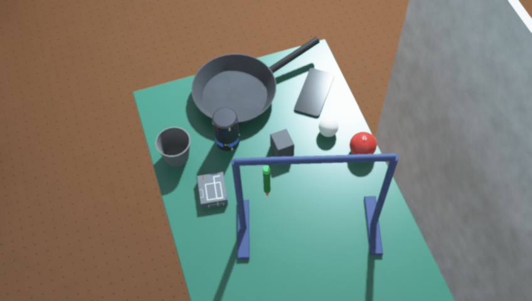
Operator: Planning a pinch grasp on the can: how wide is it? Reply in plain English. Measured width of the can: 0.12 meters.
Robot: 0.12 meters wide.
